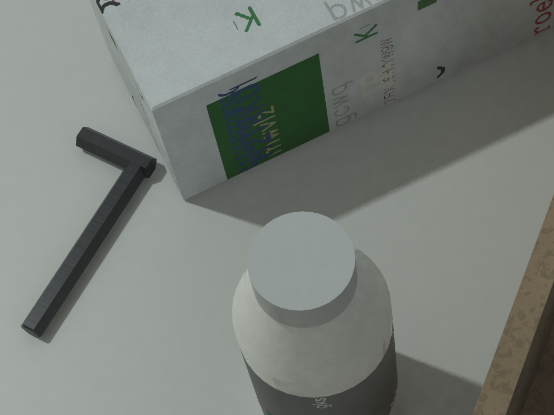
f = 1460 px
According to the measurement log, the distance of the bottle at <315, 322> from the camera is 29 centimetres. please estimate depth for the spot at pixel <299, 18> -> around 35.4 centimetres
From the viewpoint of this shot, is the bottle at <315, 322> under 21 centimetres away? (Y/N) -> N
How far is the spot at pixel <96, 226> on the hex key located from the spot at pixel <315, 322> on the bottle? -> around 11.1 centimetres
